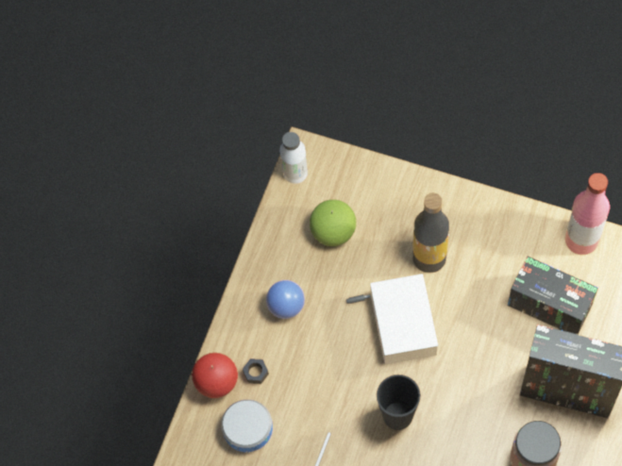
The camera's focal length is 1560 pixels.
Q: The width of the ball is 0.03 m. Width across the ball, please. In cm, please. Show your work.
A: Actual size ≈ 3.0 cm (given)
No estimate is needed, so the answer is 3.0 cm.
